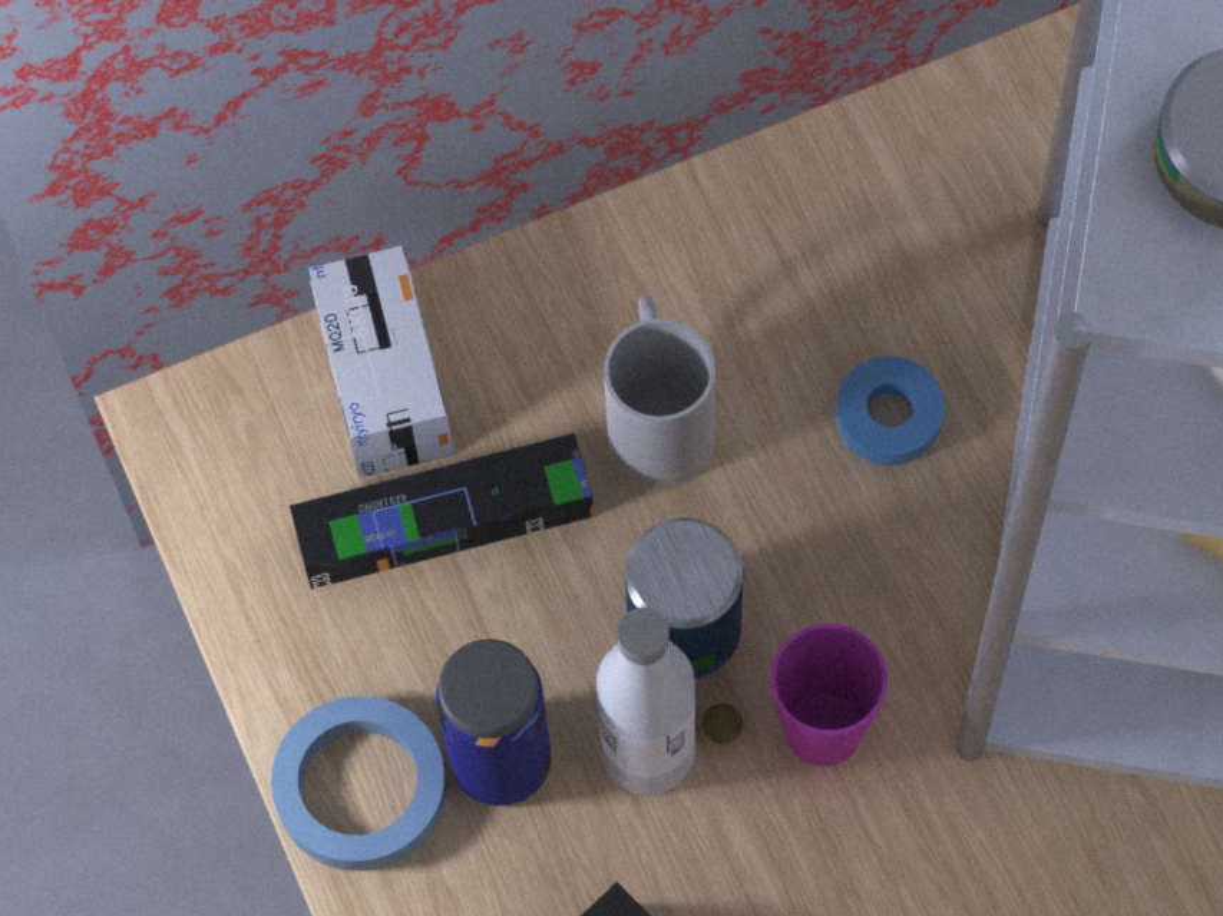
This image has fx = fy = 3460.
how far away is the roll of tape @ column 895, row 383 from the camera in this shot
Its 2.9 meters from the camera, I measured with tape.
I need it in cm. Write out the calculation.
Depth = 290.0 cm, as given
There's nothing to calculate: the depth is 290.0 cm.
